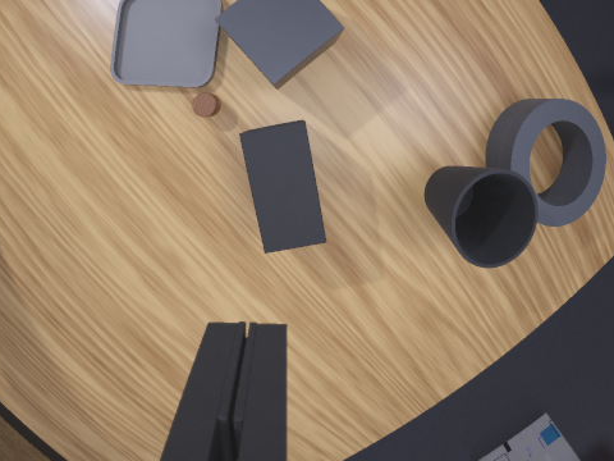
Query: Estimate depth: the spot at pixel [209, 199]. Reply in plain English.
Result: 34 cm or so.
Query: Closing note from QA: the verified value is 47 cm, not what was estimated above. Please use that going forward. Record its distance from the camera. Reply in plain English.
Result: 47 cm, going by the figure you gave.
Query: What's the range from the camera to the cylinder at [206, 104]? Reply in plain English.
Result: 40.9 cm from the camera.
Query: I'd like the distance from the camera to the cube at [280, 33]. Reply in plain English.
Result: That's 33.8 cm.
